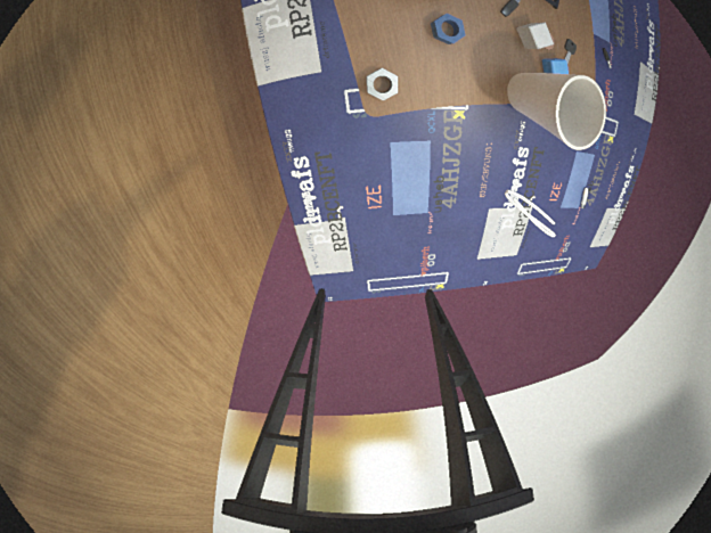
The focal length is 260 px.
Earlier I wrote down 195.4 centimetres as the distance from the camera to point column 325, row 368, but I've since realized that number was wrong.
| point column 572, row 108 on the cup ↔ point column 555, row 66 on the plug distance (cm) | 6.2 |
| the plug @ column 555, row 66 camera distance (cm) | 17.6 |
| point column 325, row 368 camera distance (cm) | 241.1 |
